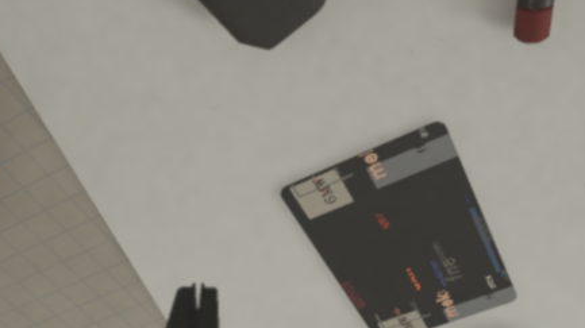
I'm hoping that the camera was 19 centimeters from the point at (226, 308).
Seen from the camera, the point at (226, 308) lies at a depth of 22.1 centimeters.
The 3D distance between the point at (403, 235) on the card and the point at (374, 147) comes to 3.7 centimeters.
